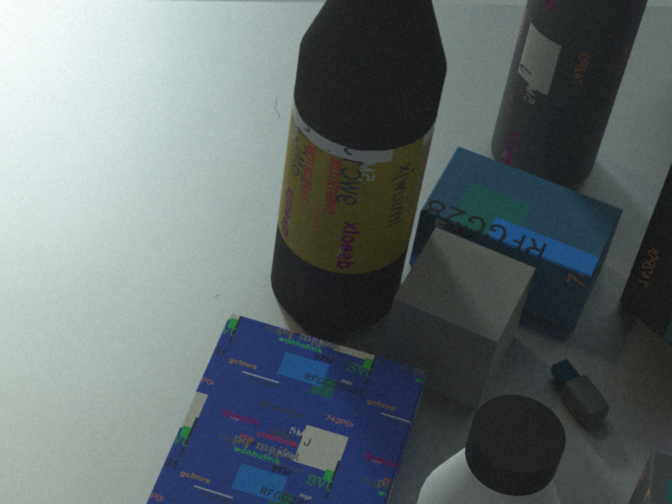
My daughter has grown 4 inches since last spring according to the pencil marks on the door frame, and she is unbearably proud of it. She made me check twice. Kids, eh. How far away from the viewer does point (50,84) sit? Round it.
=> 32 inches.
